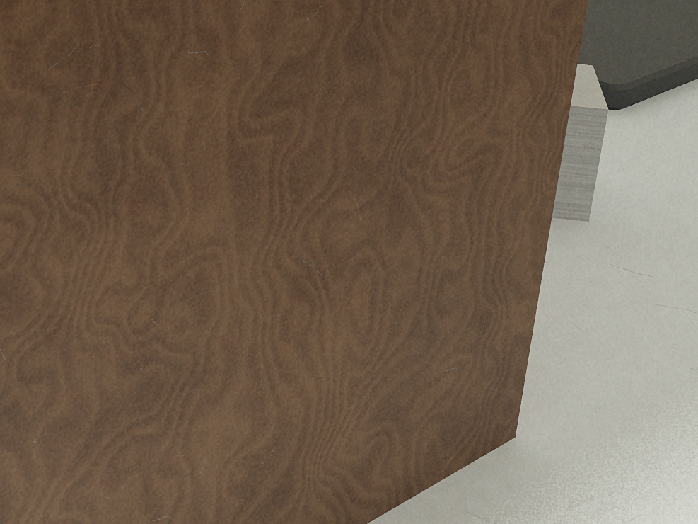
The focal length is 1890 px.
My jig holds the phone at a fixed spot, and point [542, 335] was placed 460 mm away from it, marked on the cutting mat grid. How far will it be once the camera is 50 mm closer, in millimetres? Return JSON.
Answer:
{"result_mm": 410}
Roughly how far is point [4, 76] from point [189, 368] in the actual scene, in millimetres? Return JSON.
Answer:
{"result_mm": 73}
